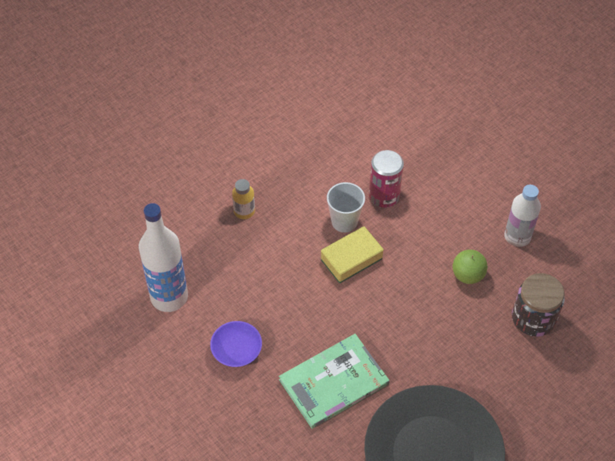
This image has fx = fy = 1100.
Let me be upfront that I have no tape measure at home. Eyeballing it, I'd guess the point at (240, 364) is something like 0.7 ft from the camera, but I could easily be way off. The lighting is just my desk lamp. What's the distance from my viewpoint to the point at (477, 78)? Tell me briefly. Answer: Approximately 8.4 ft.
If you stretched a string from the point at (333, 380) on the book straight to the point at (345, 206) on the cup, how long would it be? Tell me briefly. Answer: I'd say 1.3 ft.
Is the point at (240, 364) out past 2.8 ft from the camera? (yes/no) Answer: Yes.
